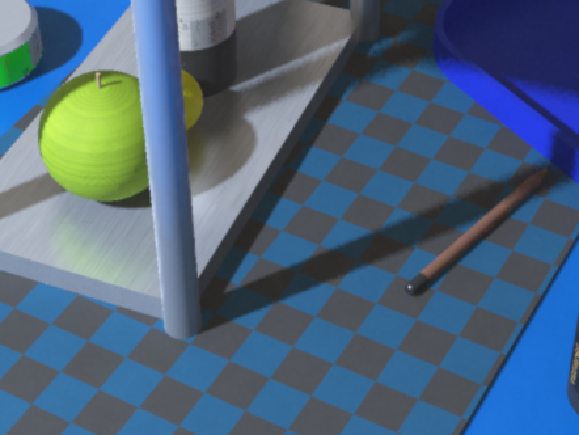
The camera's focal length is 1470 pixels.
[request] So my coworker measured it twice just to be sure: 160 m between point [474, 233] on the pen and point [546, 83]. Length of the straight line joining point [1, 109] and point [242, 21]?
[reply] 178 mm
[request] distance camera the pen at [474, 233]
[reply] 885 mm
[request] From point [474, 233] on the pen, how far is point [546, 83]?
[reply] I think there's been a mix-up: it looks like 163 mm, not 160 m.
